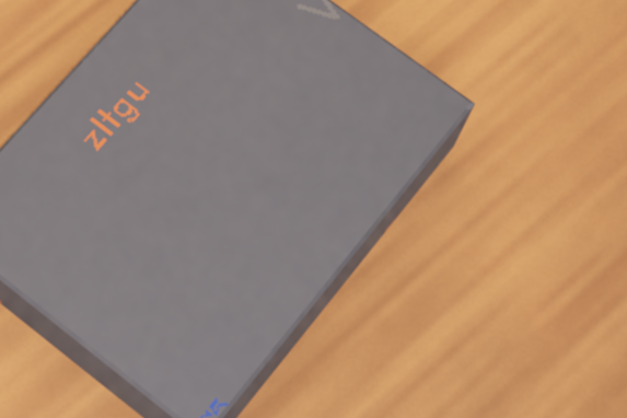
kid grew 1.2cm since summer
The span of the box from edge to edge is 9cm.
